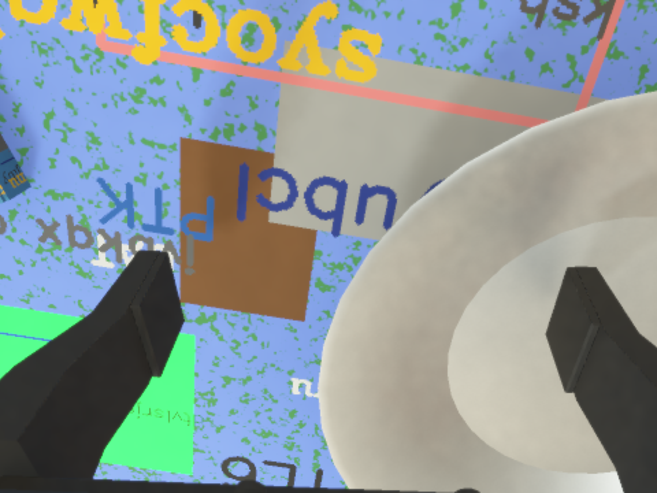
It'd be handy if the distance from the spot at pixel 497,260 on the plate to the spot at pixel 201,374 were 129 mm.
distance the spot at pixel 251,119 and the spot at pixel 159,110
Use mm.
23 mm

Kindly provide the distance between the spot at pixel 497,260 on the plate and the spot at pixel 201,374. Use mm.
102 mm

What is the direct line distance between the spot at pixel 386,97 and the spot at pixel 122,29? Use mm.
65 mm

